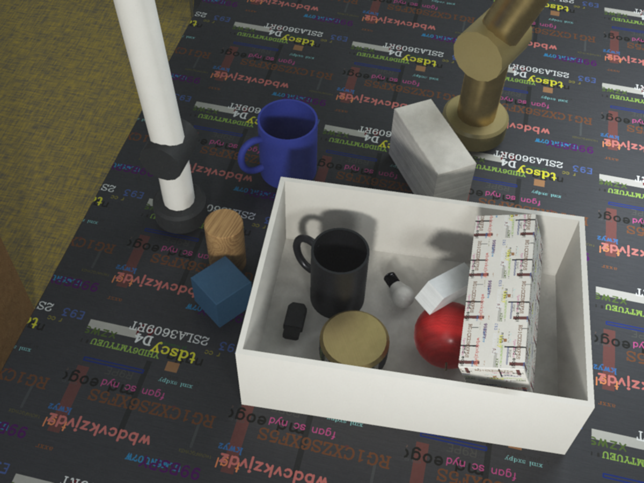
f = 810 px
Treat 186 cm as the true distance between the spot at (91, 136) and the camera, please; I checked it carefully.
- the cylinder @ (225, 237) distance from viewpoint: 74 cm
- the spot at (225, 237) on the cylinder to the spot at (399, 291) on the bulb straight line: 17 cm
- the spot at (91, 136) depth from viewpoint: 186 cm
